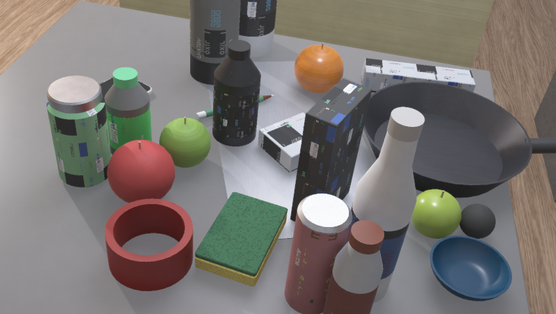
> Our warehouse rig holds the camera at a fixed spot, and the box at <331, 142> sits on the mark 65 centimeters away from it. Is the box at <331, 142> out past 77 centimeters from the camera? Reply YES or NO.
NO
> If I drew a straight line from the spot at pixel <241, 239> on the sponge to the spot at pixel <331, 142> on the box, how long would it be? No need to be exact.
15 centimeters
